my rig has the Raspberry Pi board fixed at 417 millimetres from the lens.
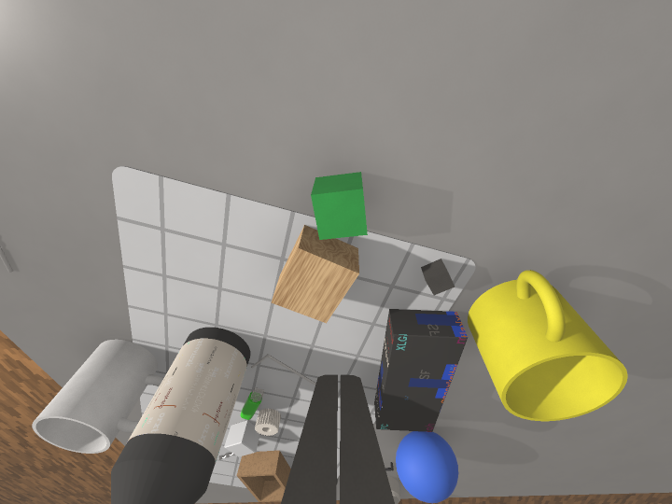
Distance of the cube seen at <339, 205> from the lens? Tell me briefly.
I'd say 199 millimetres.

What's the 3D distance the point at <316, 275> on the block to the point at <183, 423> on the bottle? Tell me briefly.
Straight line: 153 millimetres.

